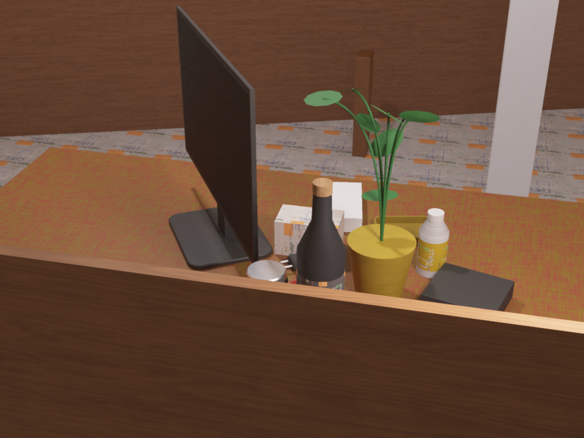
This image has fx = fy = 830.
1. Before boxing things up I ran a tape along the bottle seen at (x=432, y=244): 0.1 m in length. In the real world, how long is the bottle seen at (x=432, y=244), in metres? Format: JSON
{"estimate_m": 0.1}
